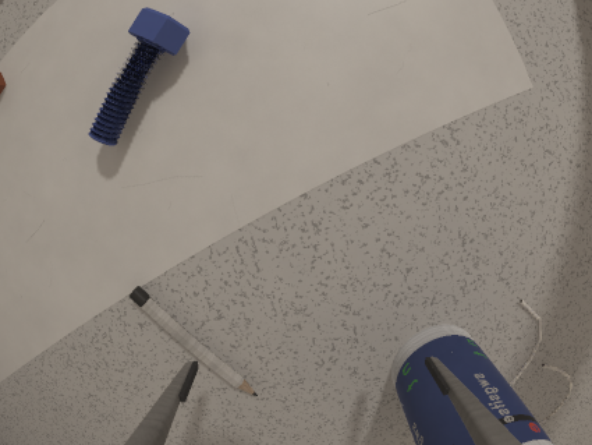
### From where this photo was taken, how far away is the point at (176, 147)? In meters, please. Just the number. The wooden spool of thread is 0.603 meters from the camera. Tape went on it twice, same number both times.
0.186

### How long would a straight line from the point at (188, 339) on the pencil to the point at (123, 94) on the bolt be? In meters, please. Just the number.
0.159

